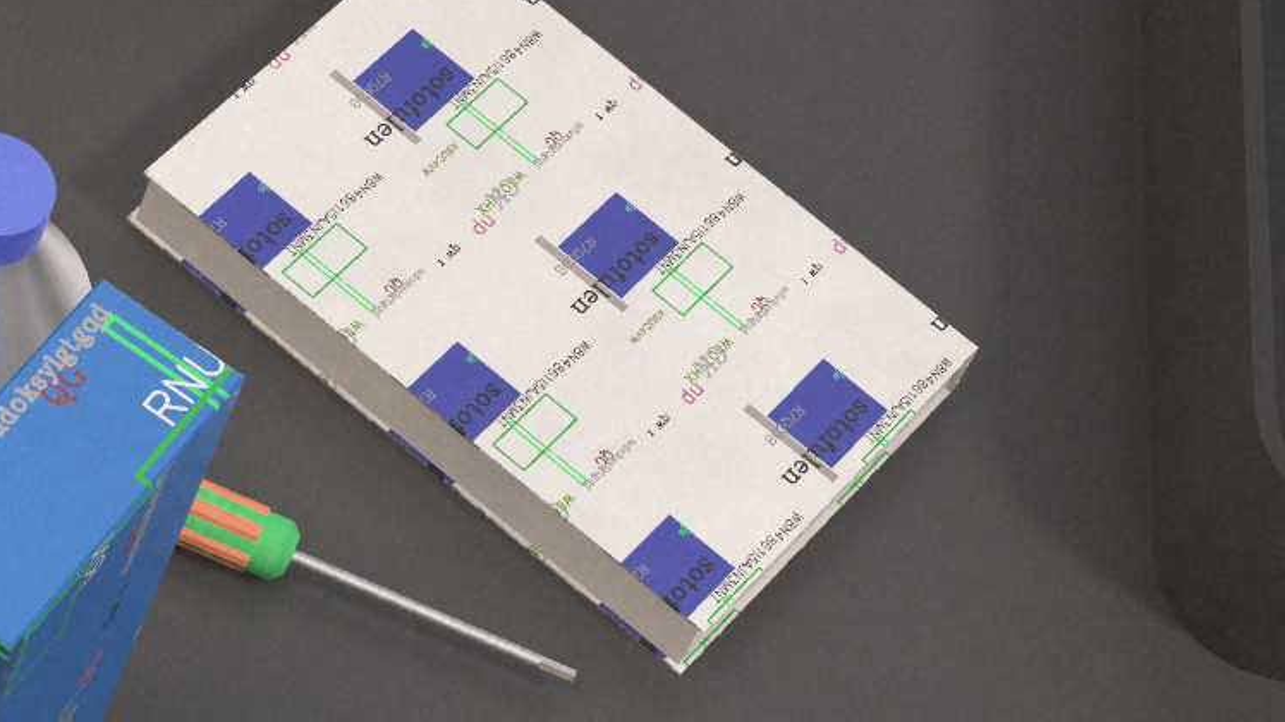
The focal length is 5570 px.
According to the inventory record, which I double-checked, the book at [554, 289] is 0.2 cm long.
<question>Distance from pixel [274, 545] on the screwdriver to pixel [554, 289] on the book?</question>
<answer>0.12 metres.</answer>
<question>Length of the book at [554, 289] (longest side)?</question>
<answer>That 0.2 cm doesn't fit this picture. I'd estimate 0.2 metres.</answer>
